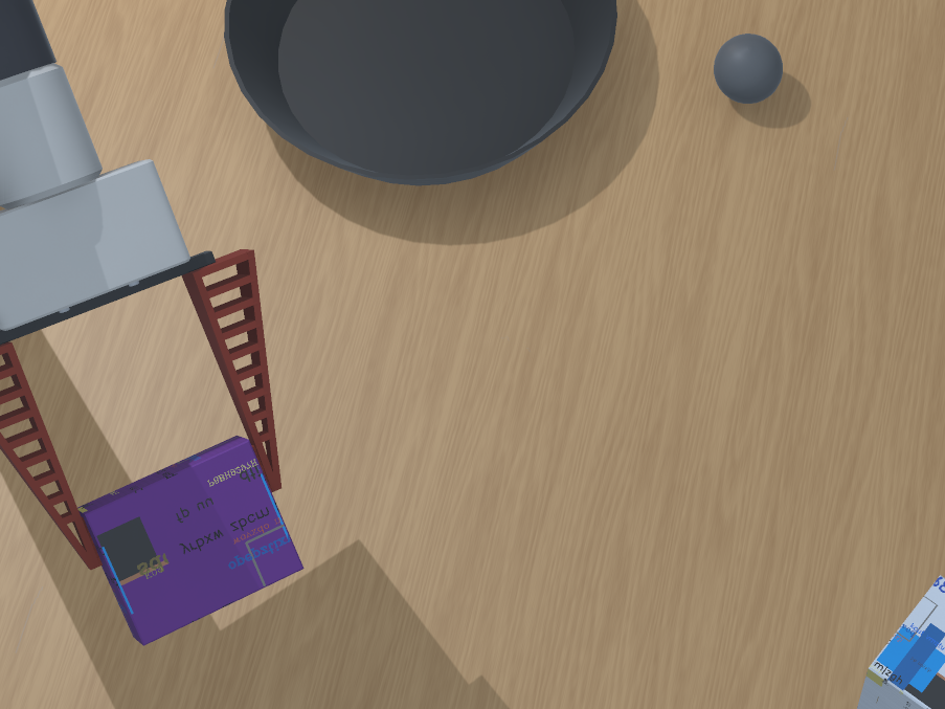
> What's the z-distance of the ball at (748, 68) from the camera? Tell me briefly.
1352 mm or so.
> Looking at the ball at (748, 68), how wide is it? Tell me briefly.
Around 42 mm across.
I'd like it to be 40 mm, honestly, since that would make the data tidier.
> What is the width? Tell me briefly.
About 42 mm across.
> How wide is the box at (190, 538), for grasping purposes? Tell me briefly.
Around 85 mm across.
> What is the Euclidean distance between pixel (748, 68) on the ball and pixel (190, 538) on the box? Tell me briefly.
Close to 485 mm.
